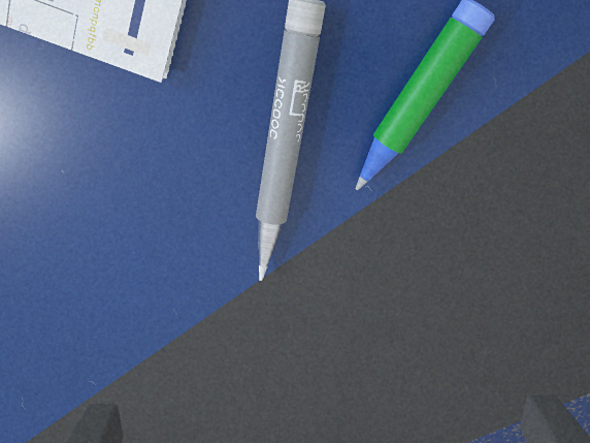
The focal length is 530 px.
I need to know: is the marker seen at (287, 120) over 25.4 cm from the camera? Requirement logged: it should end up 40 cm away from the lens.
No.
